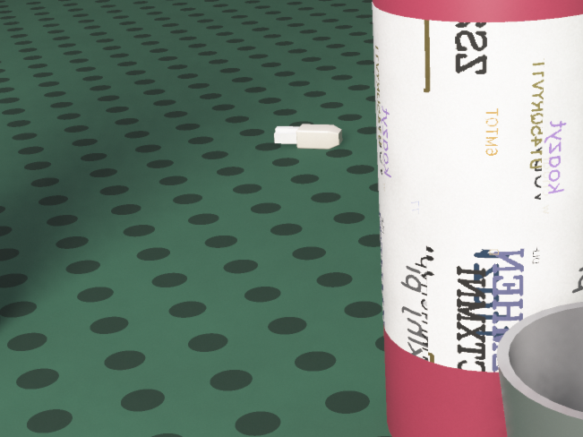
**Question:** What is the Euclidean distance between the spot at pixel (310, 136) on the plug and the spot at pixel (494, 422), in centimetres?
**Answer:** 36.8

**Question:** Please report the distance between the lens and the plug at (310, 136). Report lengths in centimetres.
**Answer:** 70.1

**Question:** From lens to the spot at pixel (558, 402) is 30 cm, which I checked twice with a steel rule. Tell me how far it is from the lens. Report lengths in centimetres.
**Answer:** 30

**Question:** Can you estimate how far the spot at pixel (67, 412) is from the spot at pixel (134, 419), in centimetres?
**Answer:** 2.7

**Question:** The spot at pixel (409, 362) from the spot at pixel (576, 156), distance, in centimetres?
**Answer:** 8.7

